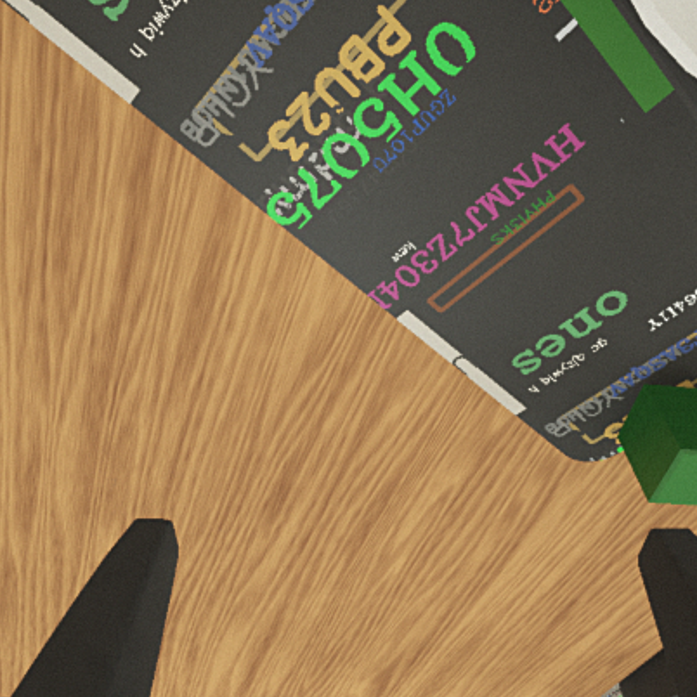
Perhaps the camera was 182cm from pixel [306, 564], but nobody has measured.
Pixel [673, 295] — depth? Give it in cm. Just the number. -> 21.1
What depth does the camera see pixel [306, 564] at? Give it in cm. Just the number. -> 30.3
